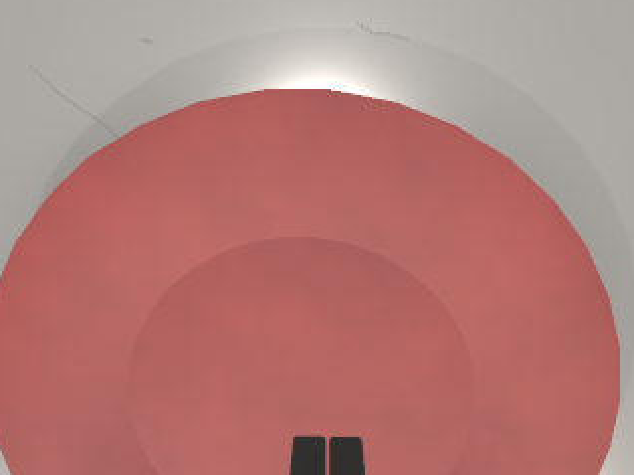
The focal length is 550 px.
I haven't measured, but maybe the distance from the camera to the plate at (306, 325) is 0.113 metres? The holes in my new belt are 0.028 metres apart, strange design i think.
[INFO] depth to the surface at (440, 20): 0.193 metres.
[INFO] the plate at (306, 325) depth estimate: 0.218 metres.
